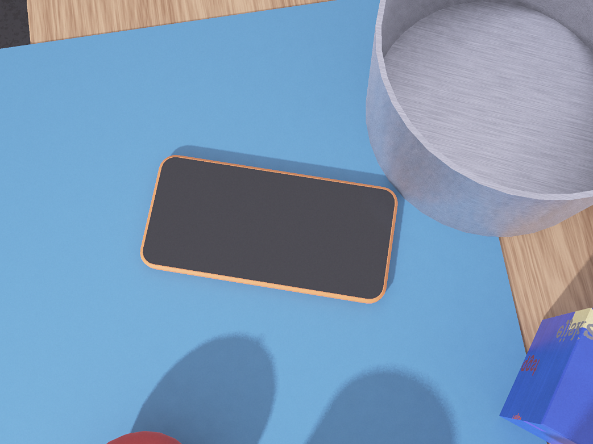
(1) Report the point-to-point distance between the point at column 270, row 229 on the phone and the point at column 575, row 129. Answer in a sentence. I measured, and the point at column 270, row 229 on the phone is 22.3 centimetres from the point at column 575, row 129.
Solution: As the crow flies, the point at column 270, row 229 on the phone to the point at column 575, row 129 is 22.3 centimetres.
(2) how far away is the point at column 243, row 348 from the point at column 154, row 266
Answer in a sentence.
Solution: Between the point at column 154, row 266 and the point at column 243, row 348, the distance is 8 centimetres.
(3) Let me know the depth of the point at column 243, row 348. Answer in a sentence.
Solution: The point at column 243, row 348 has a depth from the camera of 42.1 centimetres.
